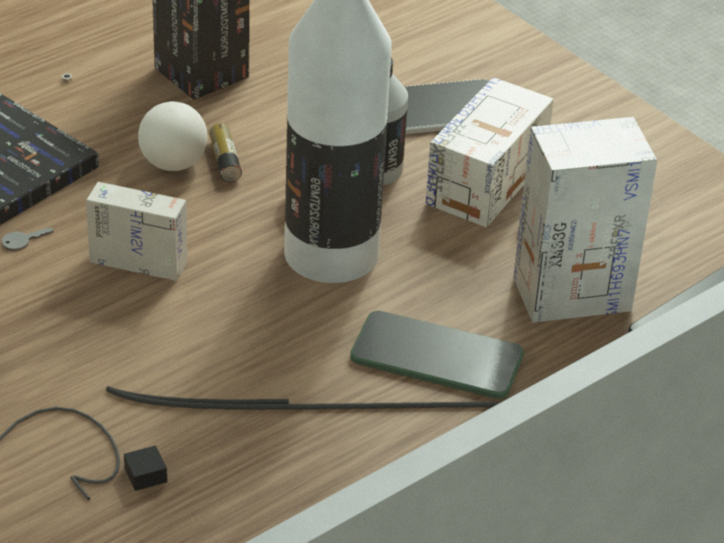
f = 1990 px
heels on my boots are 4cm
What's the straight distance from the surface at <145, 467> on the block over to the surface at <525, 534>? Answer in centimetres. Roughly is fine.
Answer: ~45cm
